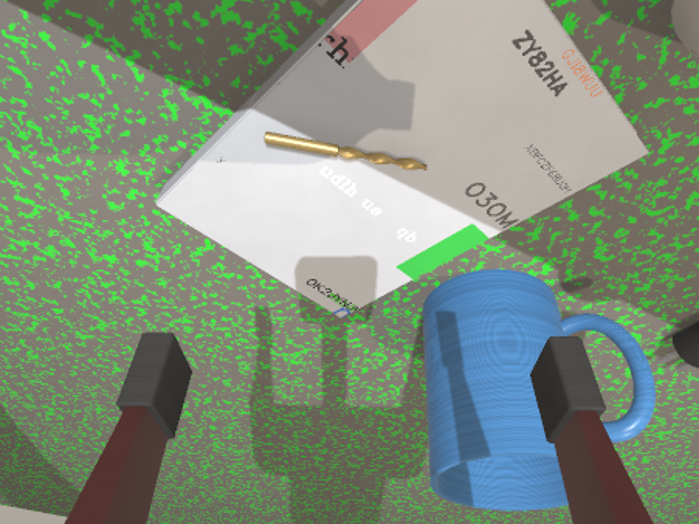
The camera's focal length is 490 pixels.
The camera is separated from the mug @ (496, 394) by 253 millimeters.
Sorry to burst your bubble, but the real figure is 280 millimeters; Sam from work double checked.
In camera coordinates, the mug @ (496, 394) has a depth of 280 millimeters.
